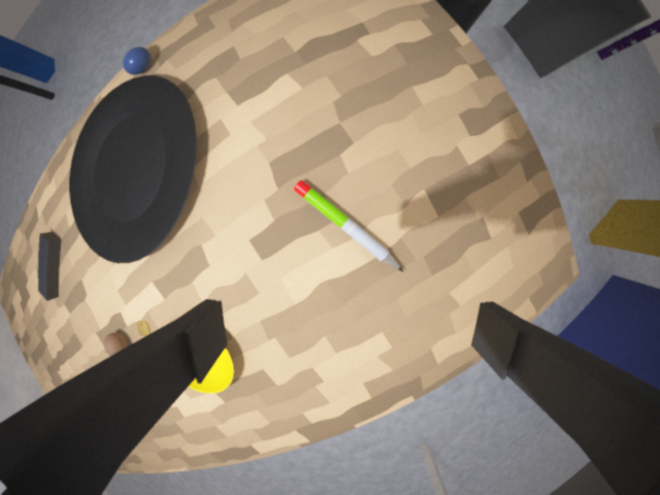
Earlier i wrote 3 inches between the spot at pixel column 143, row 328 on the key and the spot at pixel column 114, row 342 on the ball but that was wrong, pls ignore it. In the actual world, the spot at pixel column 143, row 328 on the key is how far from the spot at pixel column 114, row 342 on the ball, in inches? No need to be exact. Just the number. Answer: 2
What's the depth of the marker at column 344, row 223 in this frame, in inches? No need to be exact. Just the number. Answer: 11
